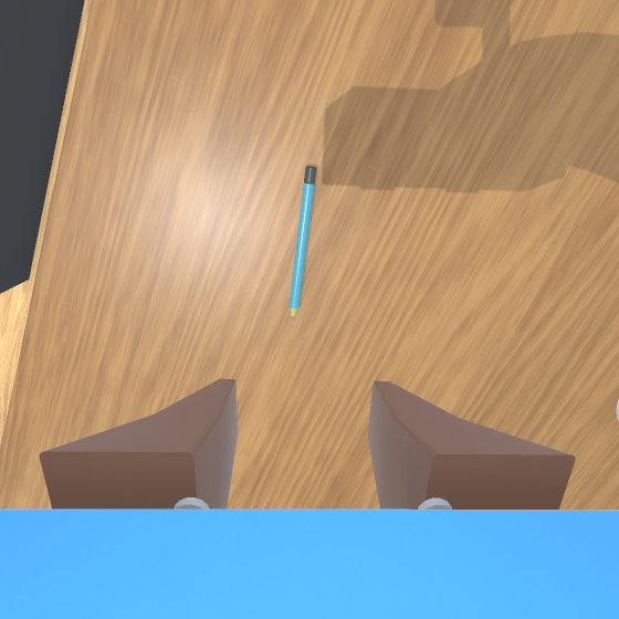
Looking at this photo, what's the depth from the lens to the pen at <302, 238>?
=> 36.9 cm
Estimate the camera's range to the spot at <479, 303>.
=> 40.7 cm
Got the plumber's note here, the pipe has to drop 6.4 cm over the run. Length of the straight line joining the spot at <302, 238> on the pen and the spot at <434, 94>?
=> 15.7 cm
